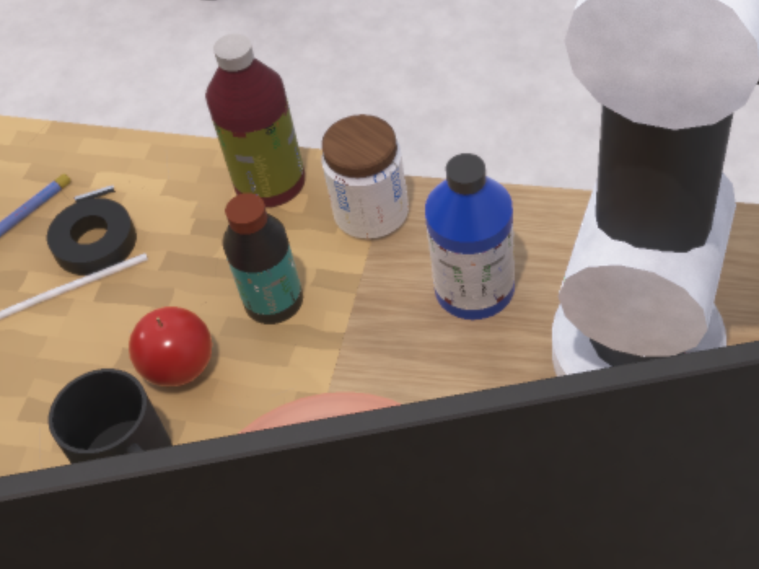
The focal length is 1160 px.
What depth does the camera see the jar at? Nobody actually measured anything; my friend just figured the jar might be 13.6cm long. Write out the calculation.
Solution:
Actual span: about 10.6 cm
Endpoints: (353, 117), (377, 236)
Span in the image = sqrt((377 - 353)^2 + (236 - 117)^2) = 121 px
Distance from the camera = focal length * actual span / span in the image = 1160 * 10.6 / 121 = 101.6 cm
